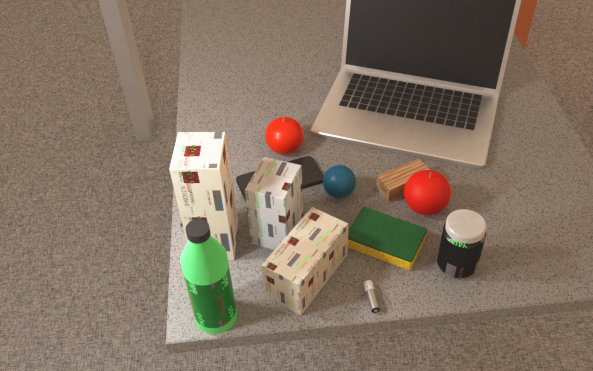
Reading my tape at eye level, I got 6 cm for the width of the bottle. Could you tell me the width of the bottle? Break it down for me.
Real size: about 6.0 cm (as stated)
No estimate is needed, so the answer is 6.0 cm.
